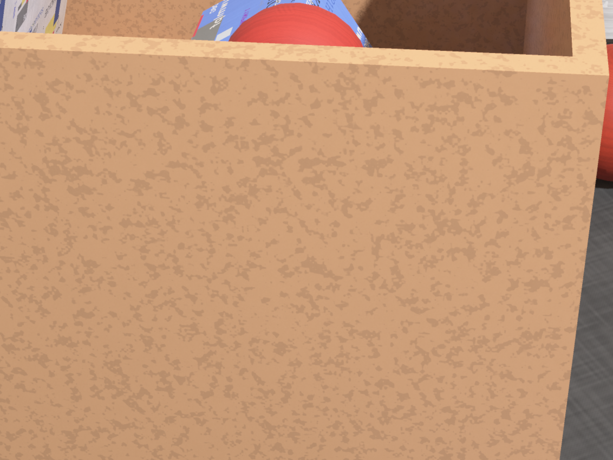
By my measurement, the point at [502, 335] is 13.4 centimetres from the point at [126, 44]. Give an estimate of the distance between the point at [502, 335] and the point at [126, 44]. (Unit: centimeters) 13.4
